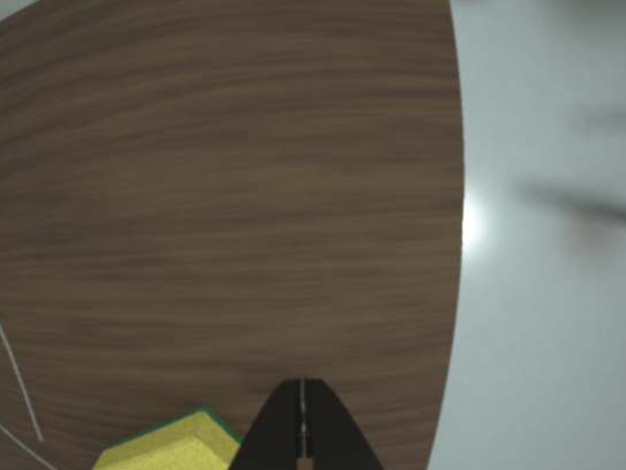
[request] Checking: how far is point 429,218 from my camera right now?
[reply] It's about 16.2 cm away.
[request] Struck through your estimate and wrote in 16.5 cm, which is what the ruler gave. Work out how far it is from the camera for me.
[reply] It's 16.5 cm.
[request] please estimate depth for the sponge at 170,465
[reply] That's 16 cm.
